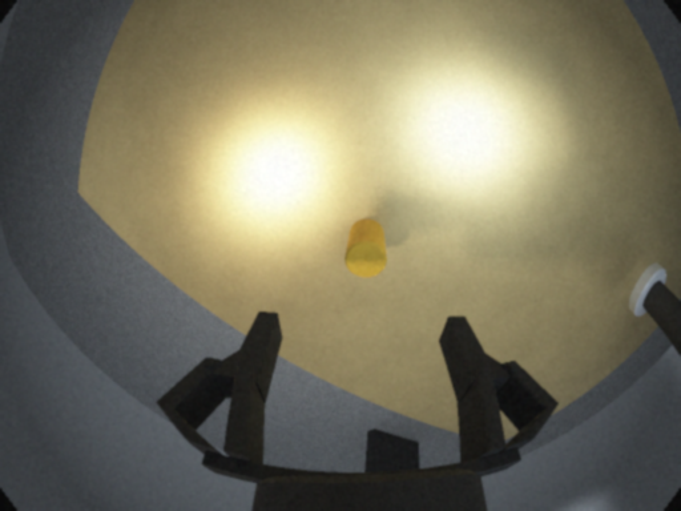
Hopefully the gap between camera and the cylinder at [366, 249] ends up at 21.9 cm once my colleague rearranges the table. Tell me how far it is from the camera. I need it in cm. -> Somewhere near 16.8 cm.
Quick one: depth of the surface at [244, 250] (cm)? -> 23.2 cm, roughly.
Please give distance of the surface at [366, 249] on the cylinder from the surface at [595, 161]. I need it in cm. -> Roughly 24 cm in a straight line.
